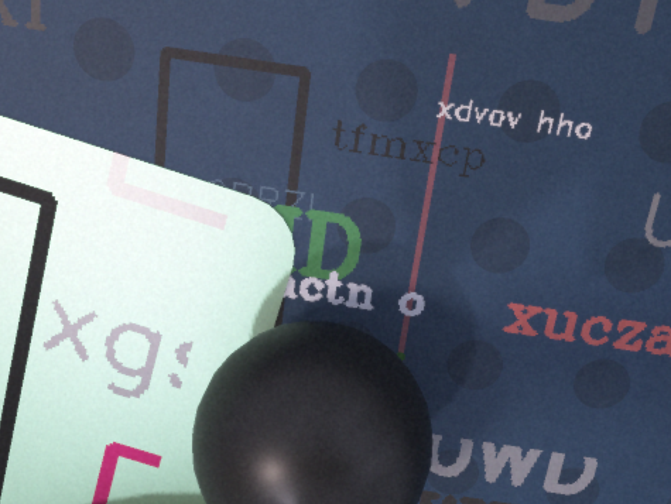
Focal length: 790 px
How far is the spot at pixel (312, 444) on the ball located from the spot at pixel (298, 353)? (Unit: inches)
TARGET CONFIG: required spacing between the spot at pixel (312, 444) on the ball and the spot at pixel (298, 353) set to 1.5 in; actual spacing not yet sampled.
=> Around 0.6 in.
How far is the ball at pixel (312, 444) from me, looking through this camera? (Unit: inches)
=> Close to 4.7 in.
